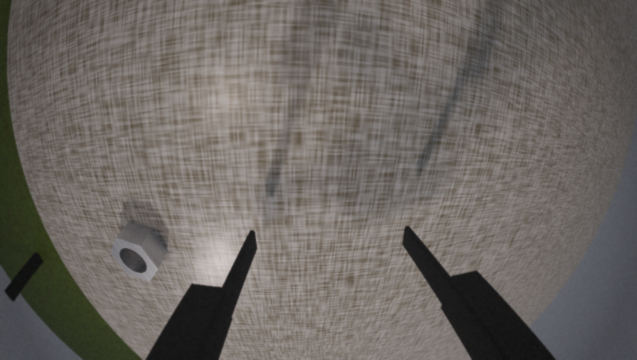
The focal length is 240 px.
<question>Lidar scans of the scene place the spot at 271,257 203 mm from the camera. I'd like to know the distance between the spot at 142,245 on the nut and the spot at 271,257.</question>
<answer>115 mm.</answer>
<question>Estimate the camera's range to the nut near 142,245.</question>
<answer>157 mm.</answer>
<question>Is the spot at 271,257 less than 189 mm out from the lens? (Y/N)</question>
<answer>N.</answer>
